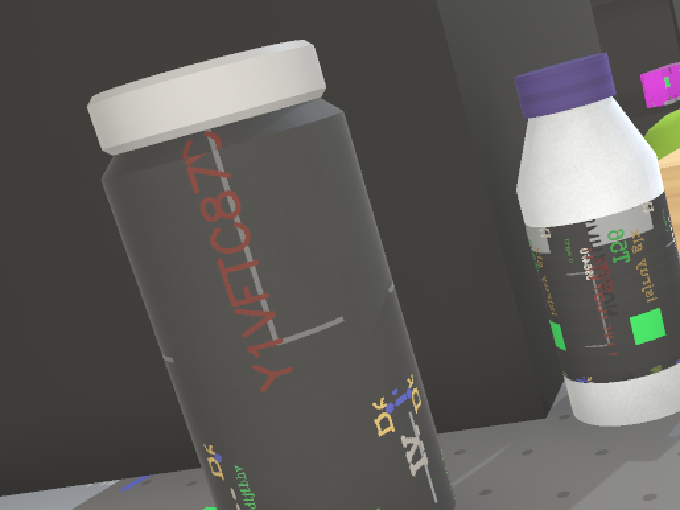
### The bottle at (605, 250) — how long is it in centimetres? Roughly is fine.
11

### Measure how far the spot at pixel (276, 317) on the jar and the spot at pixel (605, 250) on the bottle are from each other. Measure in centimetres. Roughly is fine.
11

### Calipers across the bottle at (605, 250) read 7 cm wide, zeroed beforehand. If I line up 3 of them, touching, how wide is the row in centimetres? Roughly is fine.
21

